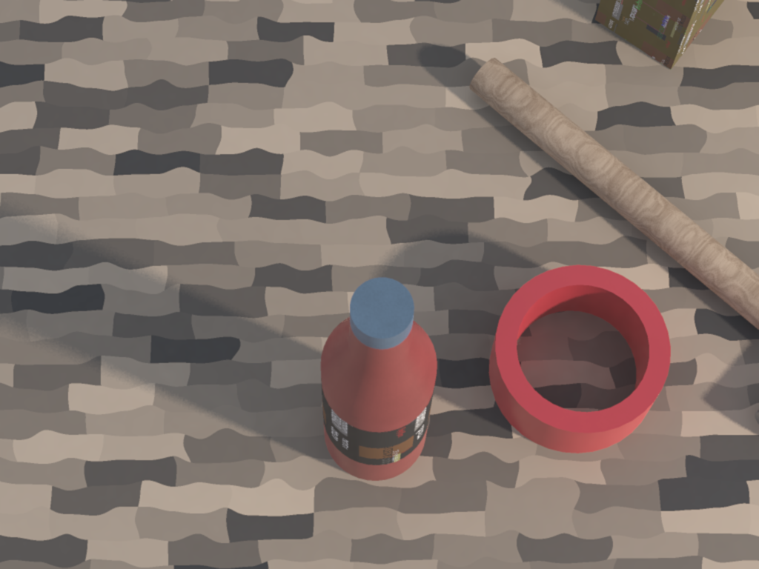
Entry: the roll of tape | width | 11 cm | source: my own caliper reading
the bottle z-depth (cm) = 96
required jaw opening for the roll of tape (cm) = 11
